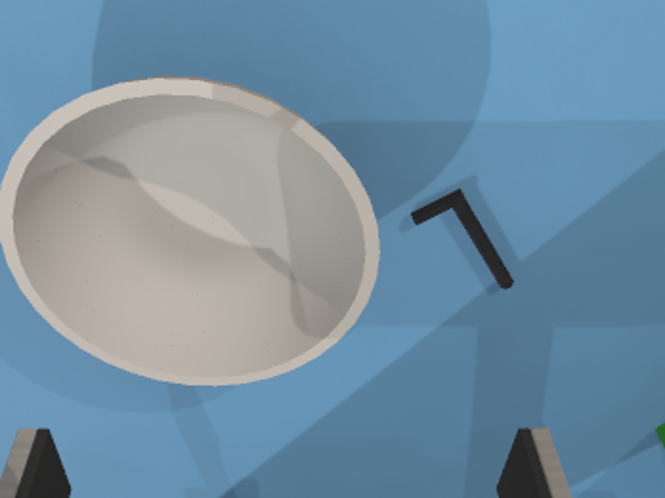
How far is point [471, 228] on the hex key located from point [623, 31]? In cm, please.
approx 5.3 cm
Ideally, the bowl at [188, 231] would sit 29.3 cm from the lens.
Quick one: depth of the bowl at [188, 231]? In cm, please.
Estimated at 16.8 cm.
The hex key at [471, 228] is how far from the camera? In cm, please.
17 cm or so.
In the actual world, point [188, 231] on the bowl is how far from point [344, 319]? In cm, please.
approx 4.5 cm
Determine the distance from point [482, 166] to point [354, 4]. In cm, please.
It comes to 4.8 cm.
